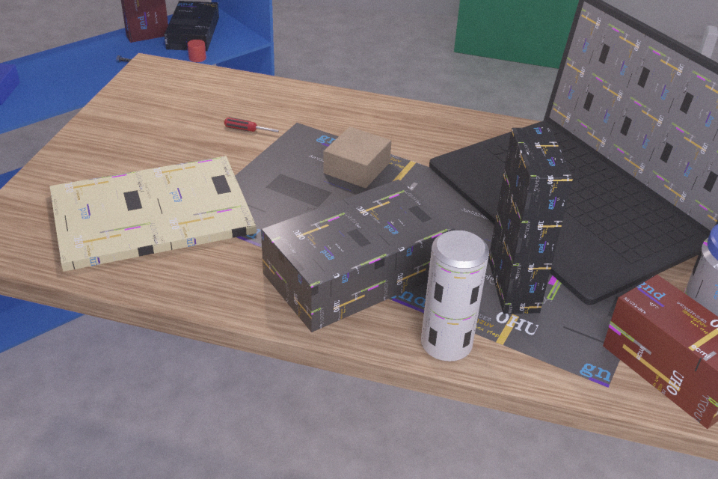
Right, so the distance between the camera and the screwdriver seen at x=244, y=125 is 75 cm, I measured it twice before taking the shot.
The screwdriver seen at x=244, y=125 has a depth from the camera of 75 cm.
